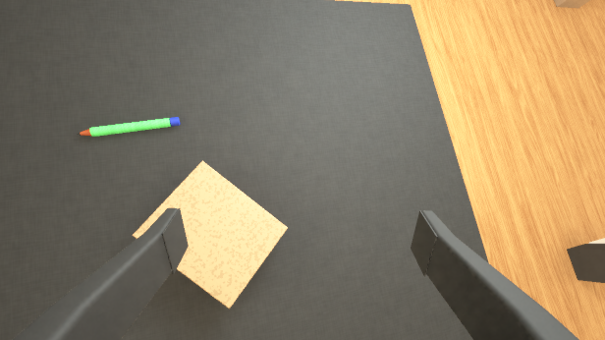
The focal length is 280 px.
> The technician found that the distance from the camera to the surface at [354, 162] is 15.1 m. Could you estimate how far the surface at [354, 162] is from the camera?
That 15.1 m doesn't fit this picture. I'd estimate 15.1 in.
